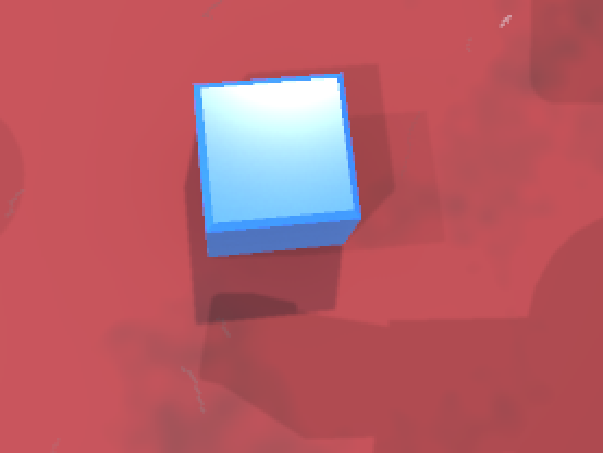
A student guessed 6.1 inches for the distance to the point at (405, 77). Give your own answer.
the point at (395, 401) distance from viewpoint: 7.2 inches.
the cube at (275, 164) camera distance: 6.4 inches.
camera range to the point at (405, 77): 7.8 inches.
